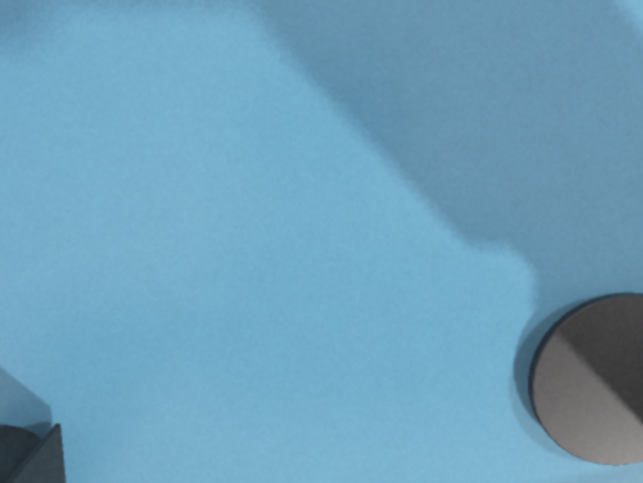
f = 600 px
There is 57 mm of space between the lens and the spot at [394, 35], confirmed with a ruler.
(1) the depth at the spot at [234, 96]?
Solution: ~58 mm
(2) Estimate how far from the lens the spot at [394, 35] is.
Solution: 57 mm
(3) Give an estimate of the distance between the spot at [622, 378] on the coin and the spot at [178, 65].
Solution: ~54 mm
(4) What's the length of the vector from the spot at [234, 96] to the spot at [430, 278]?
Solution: ~26 mm
